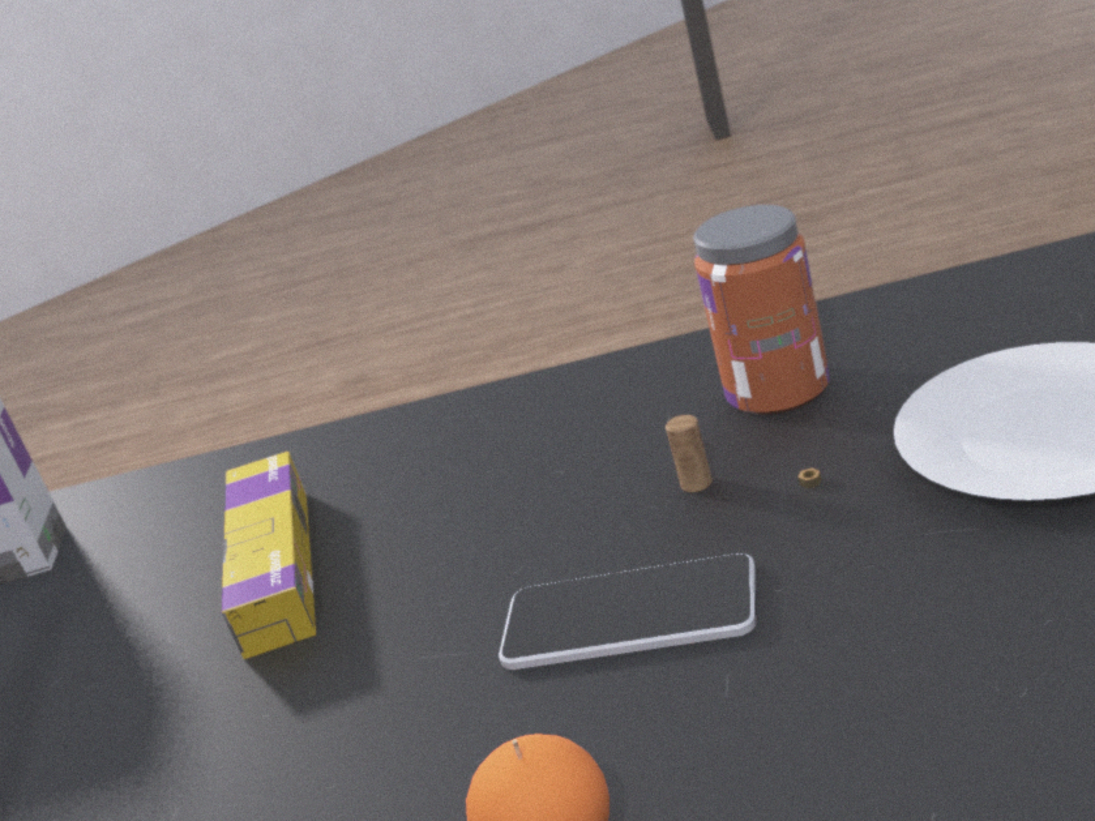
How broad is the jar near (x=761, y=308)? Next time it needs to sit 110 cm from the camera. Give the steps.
Depth ≈ 97.1 cm
Endpoints: (709, 321), (814, 298)
Size in the image = √((814 - 709)² + (321 - 298)²) = 107 px
Focal length ≈ 1390 px
True size = depth × size in the image / focal length = 97.1 × 107 / 1390 = 7.5 cm
